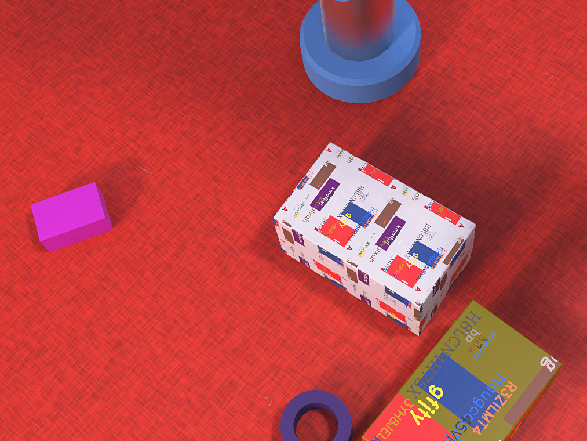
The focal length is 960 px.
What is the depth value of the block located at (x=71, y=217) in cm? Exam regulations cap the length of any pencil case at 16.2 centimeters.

76.8 centimeters.

